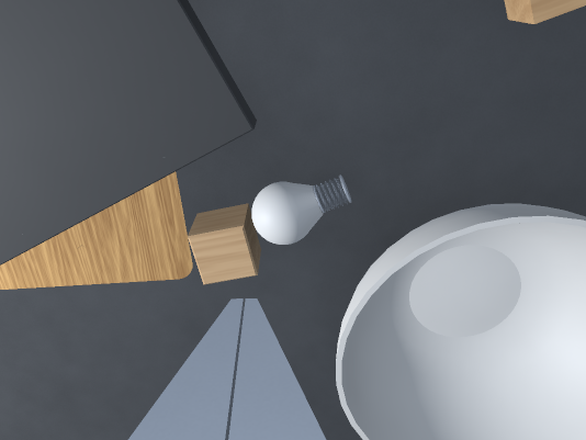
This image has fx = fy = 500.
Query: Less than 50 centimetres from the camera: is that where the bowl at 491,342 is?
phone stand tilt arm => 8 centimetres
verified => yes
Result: yes
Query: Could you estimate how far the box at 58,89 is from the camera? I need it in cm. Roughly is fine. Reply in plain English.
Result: About 25 centimetres from the camera.
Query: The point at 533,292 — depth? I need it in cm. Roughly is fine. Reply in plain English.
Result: The camera is 32 centimetres from the point at 533,292.
